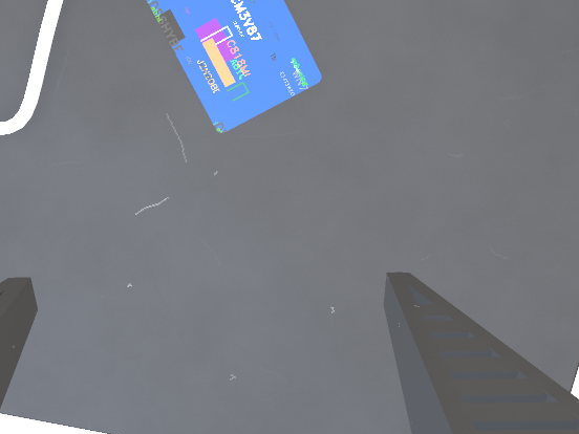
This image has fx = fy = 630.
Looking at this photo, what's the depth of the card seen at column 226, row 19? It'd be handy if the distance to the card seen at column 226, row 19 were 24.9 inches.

about 10.9 inches

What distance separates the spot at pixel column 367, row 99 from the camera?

about 11.3 inches

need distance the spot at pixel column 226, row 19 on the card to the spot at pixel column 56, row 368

about 7.5 inches

